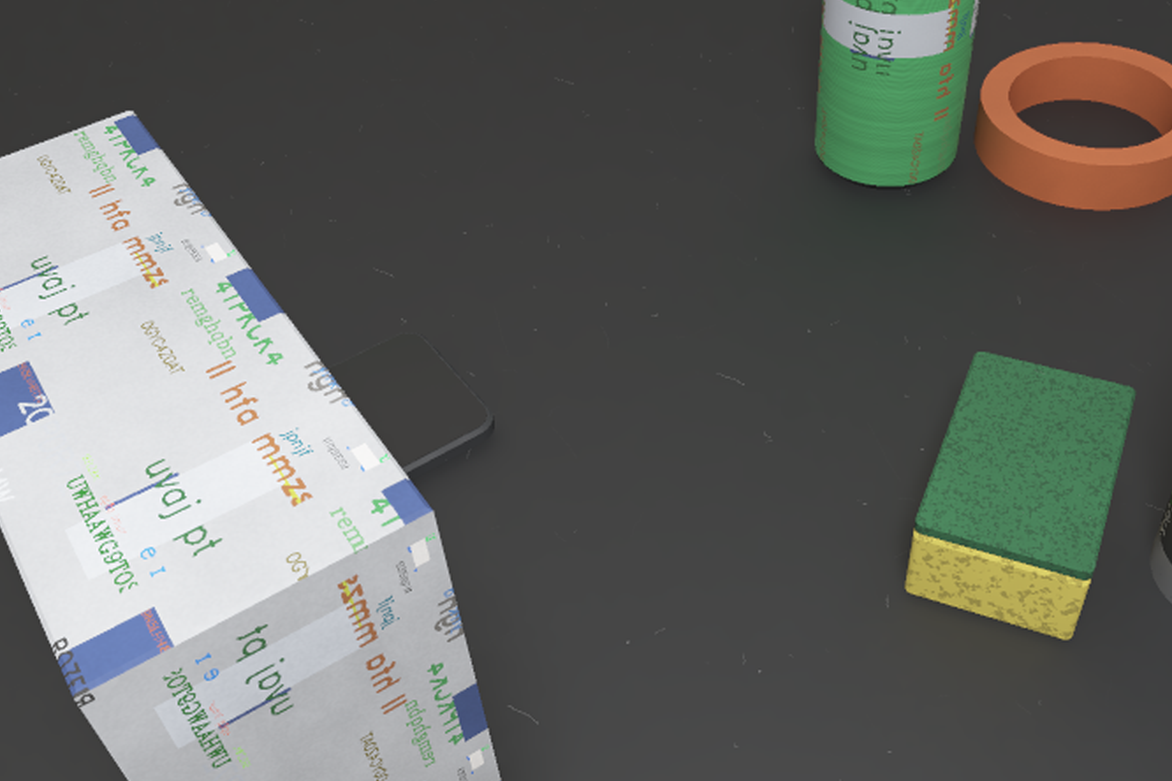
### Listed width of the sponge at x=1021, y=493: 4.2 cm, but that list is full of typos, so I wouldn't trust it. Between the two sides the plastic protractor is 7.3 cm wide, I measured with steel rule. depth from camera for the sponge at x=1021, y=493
42.6 cm.

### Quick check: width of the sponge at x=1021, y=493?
It's about 5.5 cm across.

